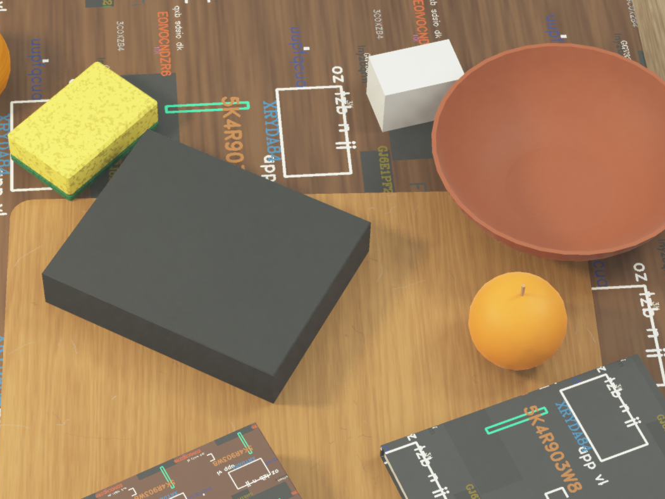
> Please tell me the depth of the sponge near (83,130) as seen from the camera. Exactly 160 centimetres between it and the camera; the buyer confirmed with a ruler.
160 centimetres
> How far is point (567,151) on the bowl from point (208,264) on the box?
29 centimetres
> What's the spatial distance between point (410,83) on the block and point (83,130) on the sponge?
24 centimetres
